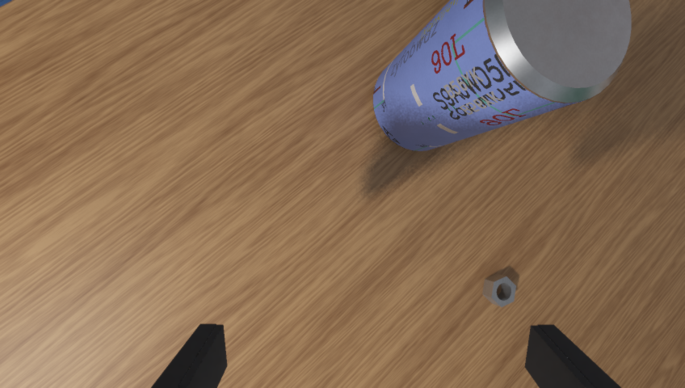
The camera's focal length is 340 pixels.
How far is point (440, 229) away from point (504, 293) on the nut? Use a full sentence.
Measured in 3D, the distance from point (504, 293) on the nut to point (440, 229) is 69 millimeters.

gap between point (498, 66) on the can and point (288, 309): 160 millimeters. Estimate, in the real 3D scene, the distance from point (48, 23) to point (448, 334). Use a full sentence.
Point (48, 23) and point (448, 334) are 285 millimeters apart.

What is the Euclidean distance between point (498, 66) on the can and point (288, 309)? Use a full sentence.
The 3D distance between point (498, 66) on the can and point (288, 309) comes to 160 millimeters.

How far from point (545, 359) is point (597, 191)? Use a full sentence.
In the real scene, point (597, 191) and point (545, 359) are separated by 219 millimeters, point to point.

